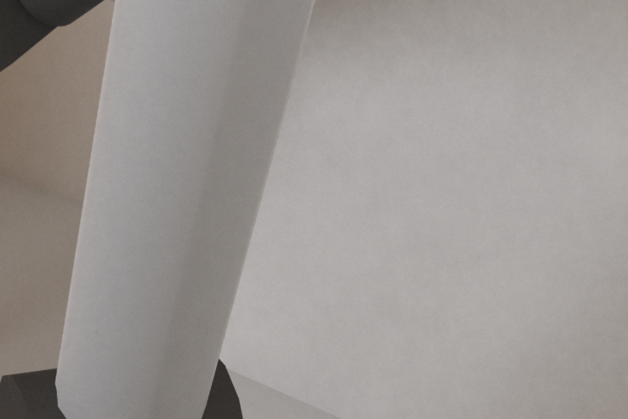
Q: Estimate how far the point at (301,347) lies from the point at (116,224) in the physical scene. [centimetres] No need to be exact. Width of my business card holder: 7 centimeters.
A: Approximately 39 centimeters.
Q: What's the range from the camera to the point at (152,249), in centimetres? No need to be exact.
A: Approximately 39 centimeters.
